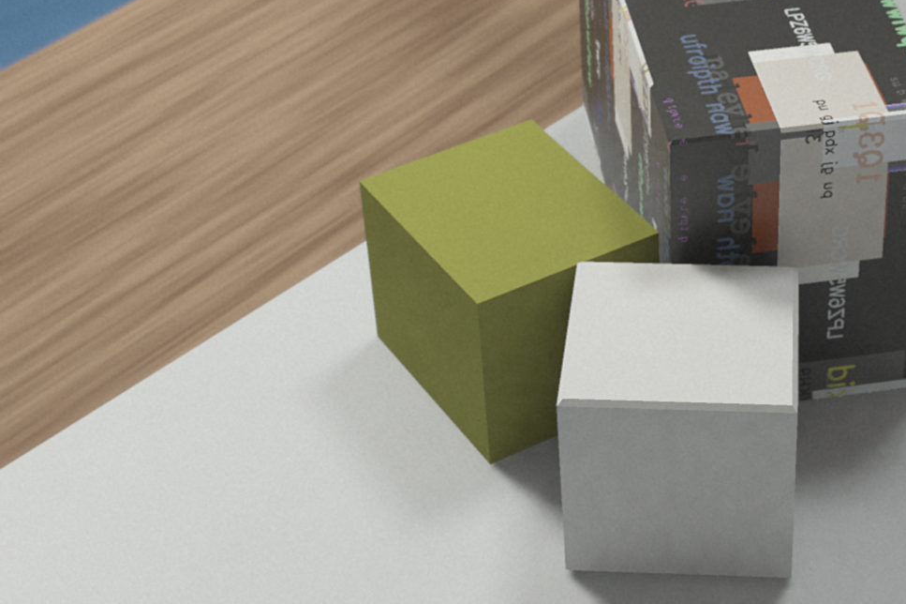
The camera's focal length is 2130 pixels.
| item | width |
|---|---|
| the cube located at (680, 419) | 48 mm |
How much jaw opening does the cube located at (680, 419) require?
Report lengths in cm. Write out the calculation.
Actual size ≈ 4.8 cm (from the question)
No estimate is needed, so the answer is 4.8 cm.
